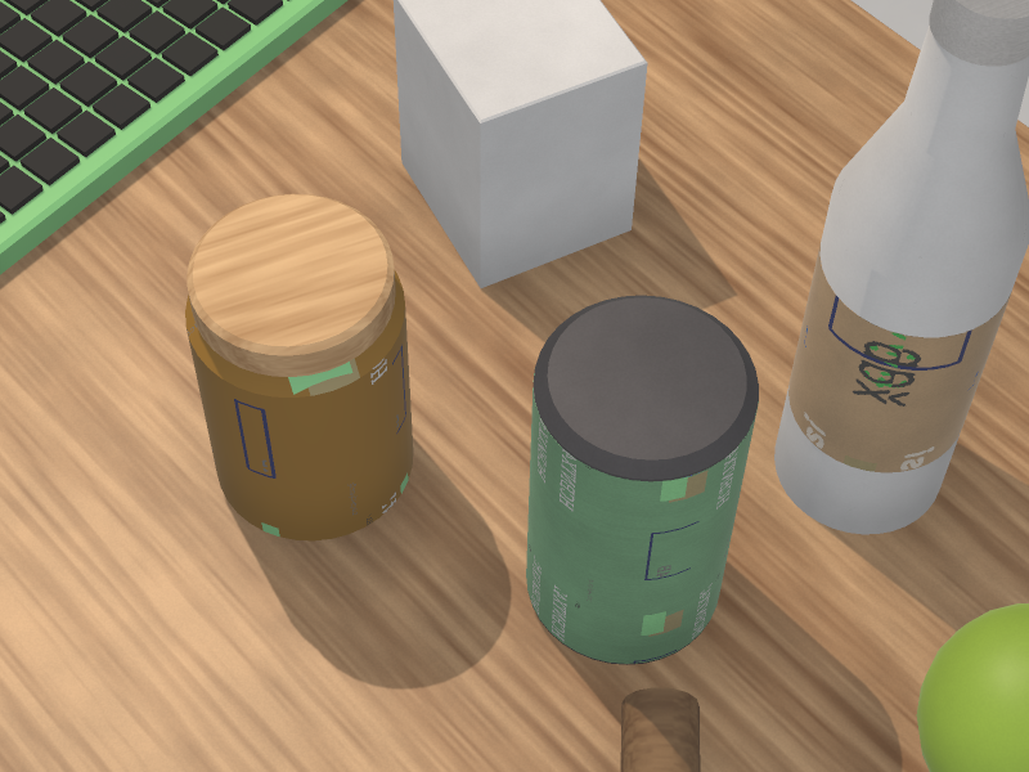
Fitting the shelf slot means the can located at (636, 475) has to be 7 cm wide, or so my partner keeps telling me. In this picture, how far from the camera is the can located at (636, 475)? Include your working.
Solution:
True size ~ 6.4 cm
Endpoints: (530, 475), (741, 484)
Size in pixels = sqrt((741 - 530)**2 + (484 - 475)**2) = 211 px
Focal length ~ 1920 px
Depth = focal length * true size / size in pixels = 1920 * 6.4 / 211 = 58.2 cm
